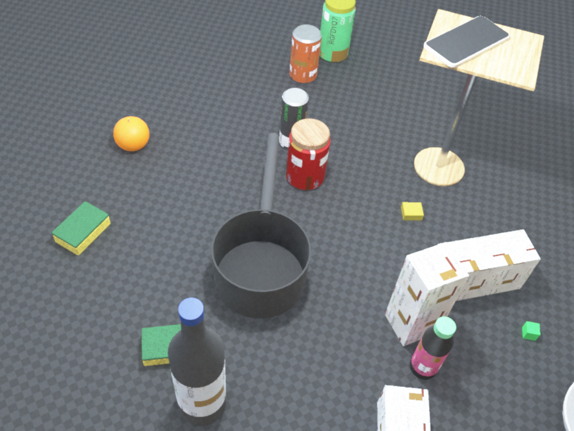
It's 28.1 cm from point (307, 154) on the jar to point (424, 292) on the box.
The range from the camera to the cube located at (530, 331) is 81.4 cm.
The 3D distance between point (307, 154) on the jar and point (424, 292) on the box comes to 28.1 cm.
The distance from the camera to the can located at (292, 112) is 94 cm.
